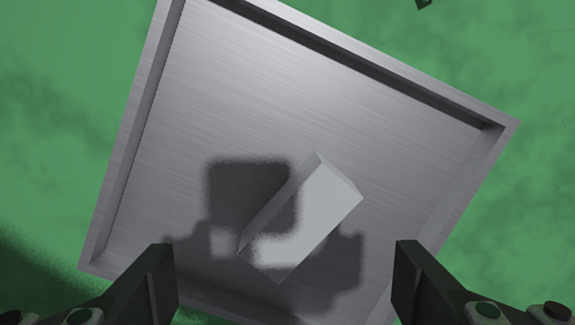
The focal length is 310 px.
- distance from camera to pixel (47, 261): 202 mm
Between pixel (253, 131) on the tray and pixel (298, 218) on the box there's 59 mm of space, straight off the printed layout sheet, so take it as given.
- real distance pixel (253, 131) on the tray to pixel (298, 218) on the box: 59 mm
